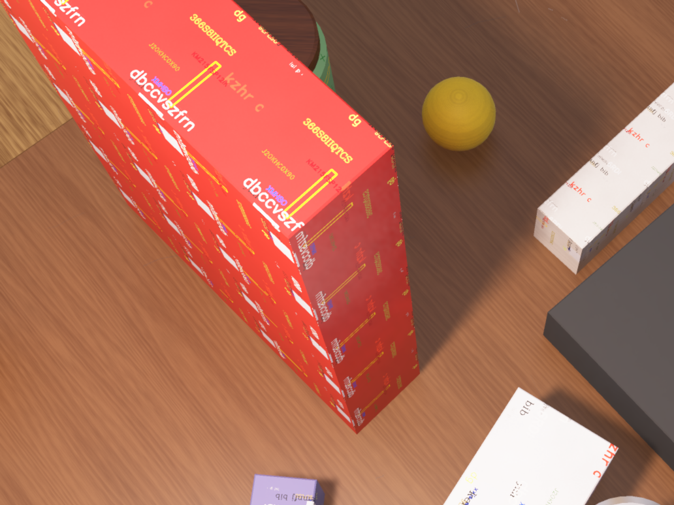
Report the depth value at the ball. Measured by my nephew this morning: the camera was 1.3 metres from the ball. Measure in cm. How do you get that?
Distance = 130.0 cm (your figure)
There's nothing to calculate: the depth is 130.0 cm.
